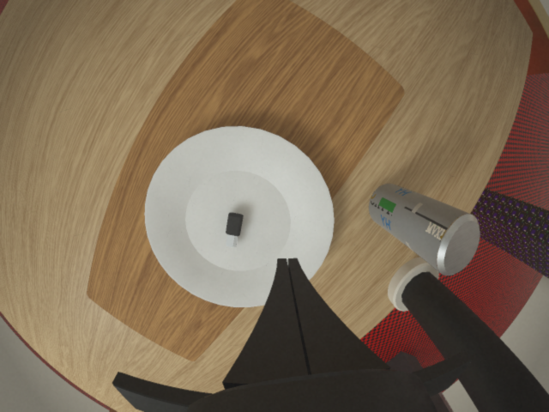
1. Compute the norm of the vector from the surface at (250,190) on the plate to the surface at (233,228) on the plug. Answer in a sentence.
It's about 4.5 cm.
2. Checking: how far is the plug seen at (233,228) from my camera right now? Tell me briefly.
23.3 cm.
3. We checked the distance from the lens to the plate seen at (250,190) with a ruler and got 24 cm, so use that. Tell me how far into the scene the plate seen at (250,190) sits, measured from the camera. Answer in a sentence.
That's 24 cm.
